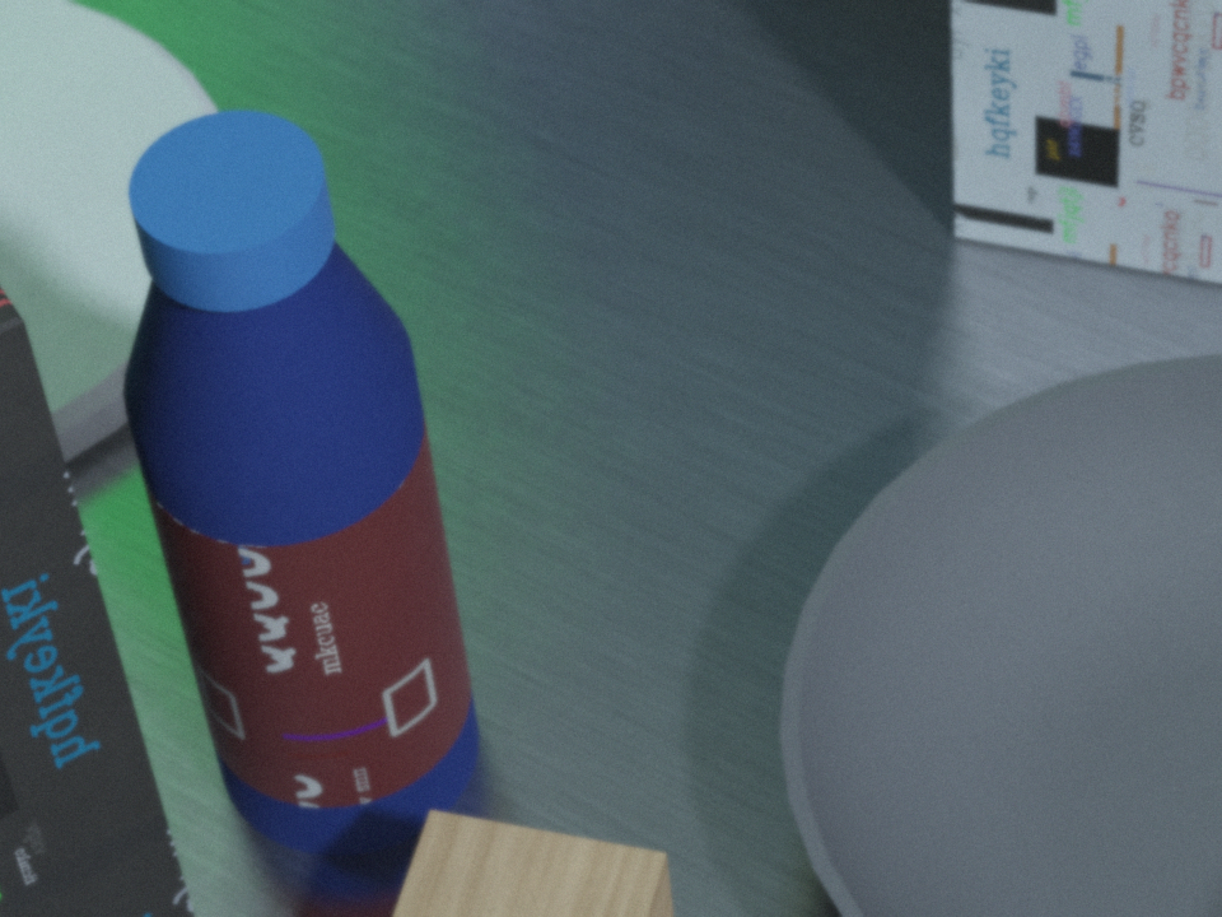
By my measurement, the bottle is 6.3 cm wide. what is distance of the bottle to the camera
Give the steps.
True size = 6.3 cm (your figure)
Opposite edges: (151, 510), (431, 454)
Apparent size = √((431 − 151)² + (510 − 454)²) = 286 px
Focal length ≈ 3900 px
Depth = focal length × true size ÷ apparent size = 3900 × 6.3 ÷ 286 = 85.9 cm
